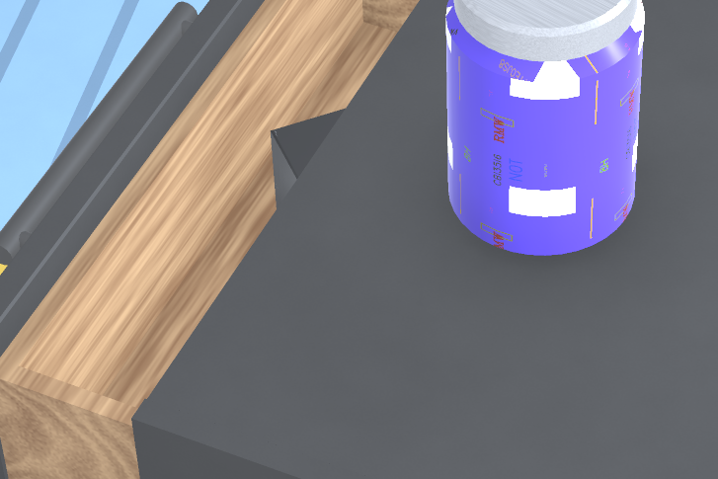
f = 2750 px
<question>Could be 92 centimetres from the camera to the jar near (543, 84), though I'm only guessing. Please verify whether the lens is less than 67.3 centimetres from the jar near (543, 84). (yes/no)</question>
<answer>no</answer>
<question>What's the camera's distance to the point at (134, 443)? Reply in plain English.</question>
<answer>Seen from the camera, the point at (134, 443) lies at a depth of 97.6 centimetres.</answer>
